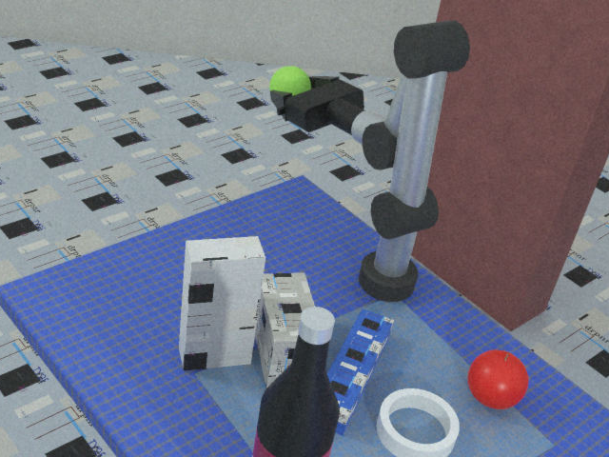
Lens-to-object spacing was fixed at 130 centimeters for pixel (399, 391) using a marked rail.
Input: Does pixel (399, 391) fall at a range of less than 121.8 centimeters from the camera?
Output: no
